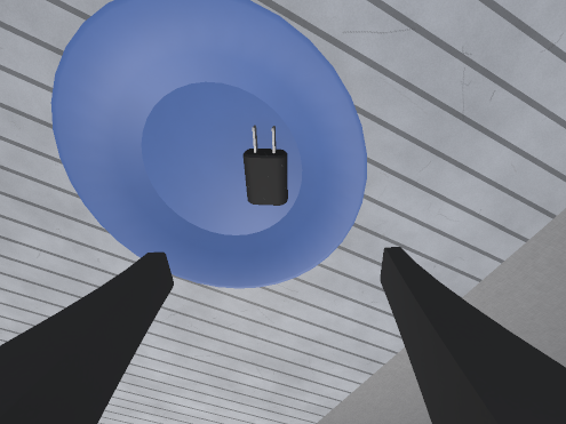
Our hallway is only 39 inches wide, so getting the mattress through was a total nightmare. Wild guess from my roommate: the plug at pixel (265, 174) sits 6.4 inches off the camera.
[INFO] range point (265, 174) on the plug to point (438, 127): 4.8 inches.
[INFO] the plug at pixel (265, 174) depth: 7.6 inches.
